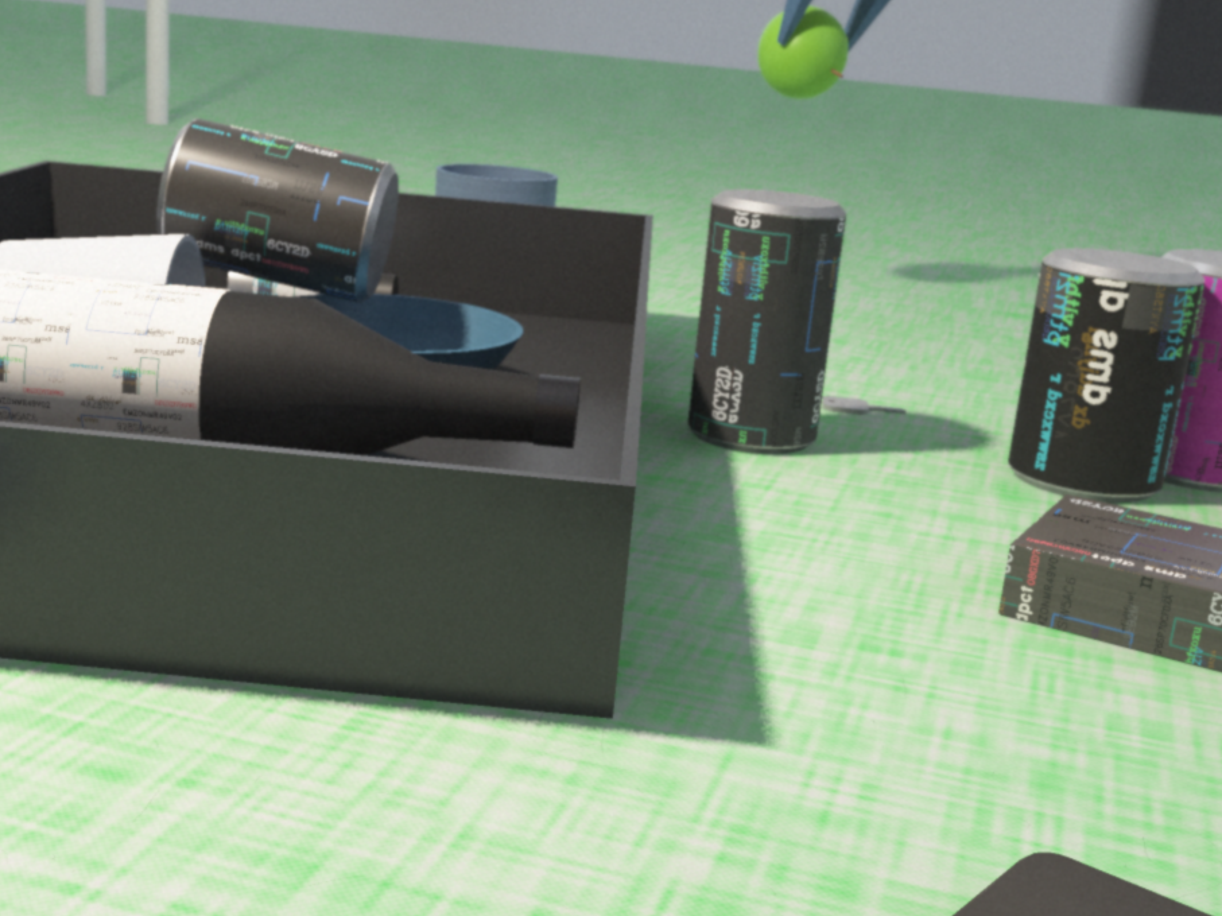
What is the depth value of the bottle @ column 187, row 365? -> ~645 mm
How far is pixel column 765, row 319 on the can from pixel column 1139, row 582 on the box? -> ~251 mm
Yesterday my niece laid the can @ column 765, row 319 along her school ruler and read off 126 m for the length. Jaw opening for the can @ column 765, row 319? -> ~64 mm
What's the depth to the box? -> ~576 mm
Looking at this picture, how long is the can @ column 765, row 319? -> That 126 m doesn't fit this picture. I'd estimate 126 mm.
